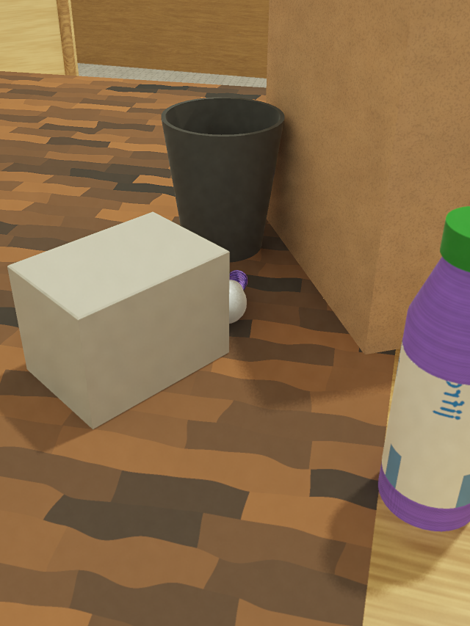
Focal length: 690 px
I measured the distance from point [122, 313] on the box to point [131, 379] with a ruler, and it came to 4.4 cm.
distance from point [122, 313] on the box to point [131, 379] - 4.4 cm
